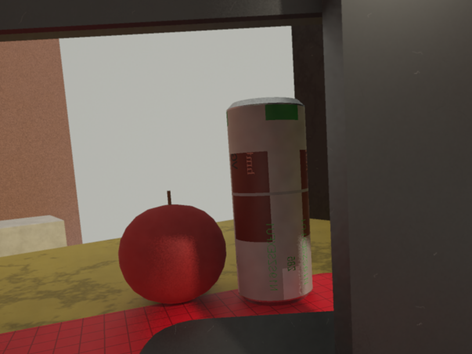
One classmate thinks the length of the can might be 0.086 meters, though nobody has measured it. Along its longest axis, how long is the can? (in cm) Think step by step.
Distance ≈ 24.1 cm
Edge pixels: (264, 98), (276, 305)
Size in the image = √((276 - 264)² + (305 - 98)²) = 207 px
Focal length ≈ 380 px
Actual size = distance × size in the image / focal length = 24.1 × 207 / 380 = 13.1 cm
